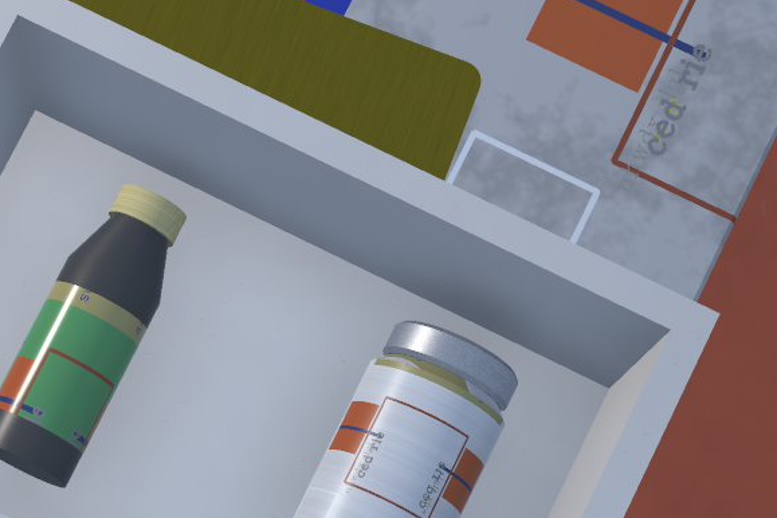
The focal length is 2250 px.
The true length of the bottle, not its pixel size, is 12.7 cm.
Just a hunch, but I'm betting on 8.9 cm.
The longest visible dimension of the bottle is 12.7 cm.
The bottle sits 90.9 cm from the camera.
